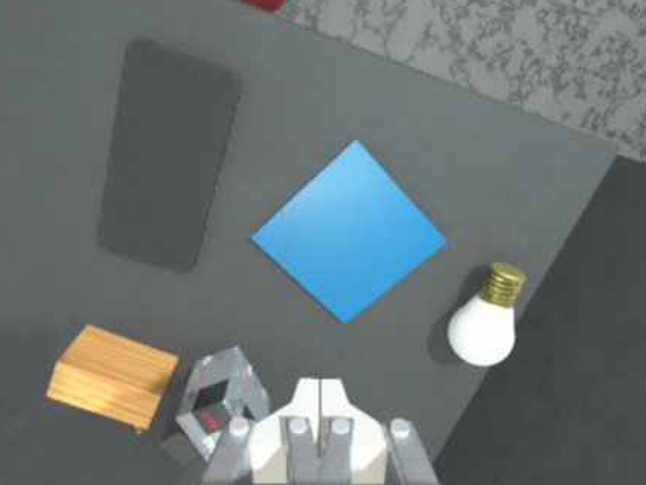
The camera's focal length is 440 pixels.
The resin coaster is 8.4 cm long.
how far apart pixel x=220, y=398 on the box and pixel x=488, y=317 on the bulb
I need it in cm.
19.8 cm.
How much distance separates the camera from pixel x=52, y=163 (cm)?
30.1 cm.
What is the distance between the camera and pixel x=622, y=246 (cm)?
66.6 cm.
